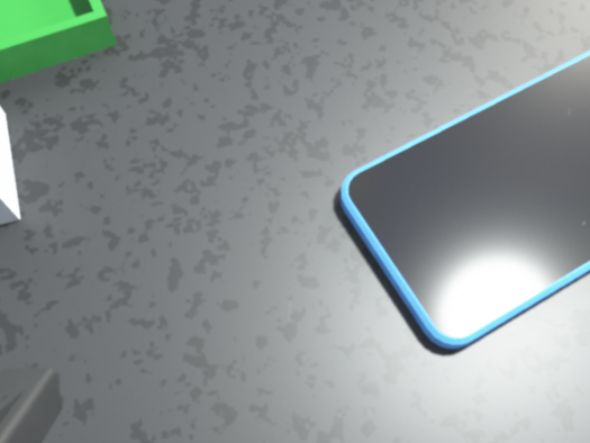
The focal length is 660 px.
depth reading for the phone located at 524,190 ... 0.223 m
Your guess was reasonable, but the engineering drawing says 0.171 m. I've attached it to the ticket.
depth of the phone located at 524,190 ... 0.171 m
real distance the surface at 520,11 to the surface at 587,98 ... 0.039 m
